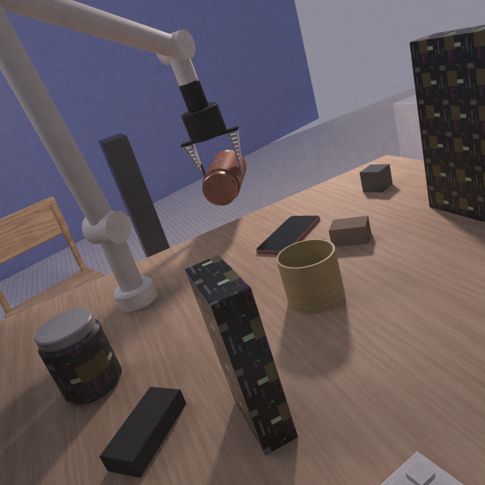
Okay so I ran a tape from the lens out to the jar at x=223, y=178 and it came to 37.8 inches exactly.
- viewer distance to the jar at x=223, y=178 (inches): 37.8
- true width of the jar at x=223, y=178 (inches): 3
